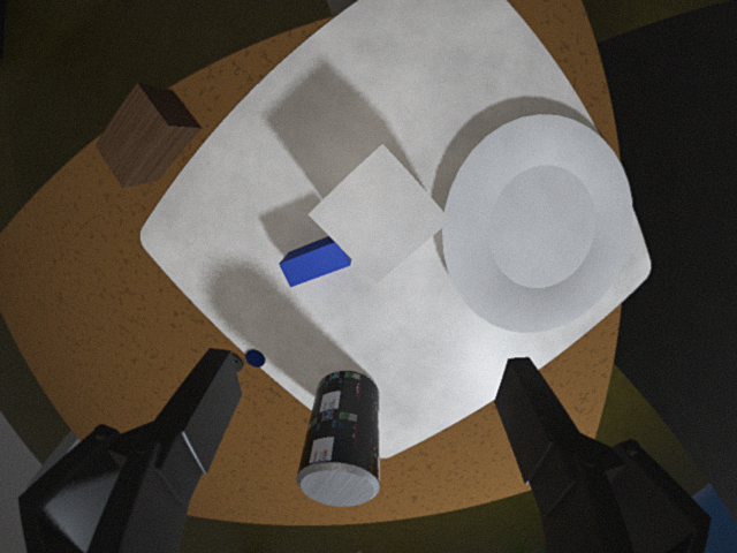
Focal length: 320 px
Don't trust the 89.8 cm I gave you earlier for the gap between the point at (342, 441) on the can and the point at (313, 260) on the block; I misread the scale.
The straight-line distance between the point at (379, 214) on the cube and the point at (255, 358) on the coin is 21 cm.
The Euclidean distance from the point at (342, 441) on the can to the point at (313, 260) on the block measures 14.1 cm.
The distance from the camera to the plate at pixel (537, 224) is 25.3 cm.
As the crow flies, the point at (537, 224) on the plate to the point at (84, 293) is 51.2 cm.
